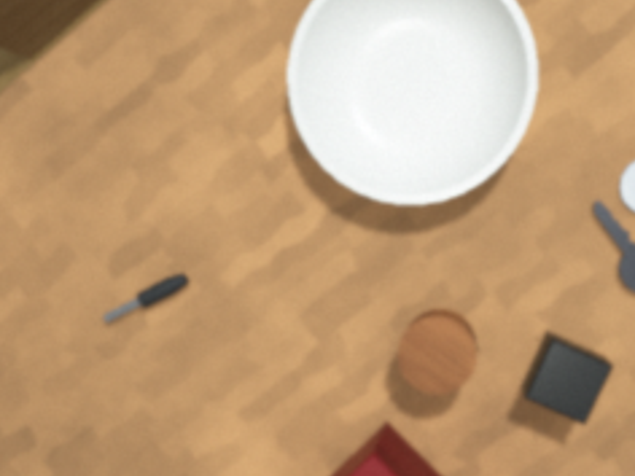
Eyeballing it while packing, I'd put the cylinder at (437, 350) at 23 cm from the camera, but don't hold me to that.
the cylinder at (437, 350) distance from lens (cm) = 31
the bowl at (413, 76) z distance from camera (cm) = 33.5
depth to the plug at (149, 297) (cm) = 35.3
